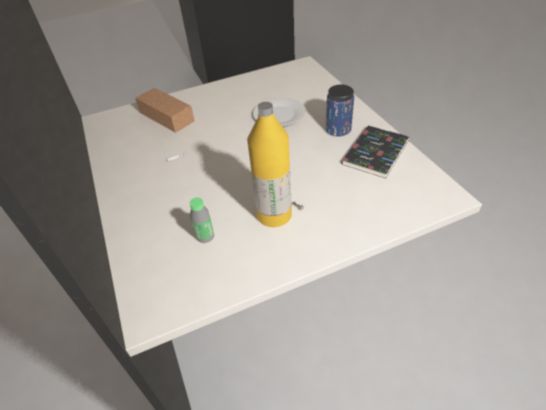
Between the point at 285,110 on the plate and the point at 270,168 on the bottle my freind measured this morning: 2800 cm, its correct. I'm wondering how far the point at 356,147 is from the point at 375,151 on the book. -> ~5.6 cm
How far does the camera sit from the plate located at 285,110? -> It's 134.6 cm away.
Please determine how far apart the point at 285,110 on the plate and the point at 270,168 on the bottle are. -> About 53.6 cm, going by the photo. Is 2800 cm a typo?
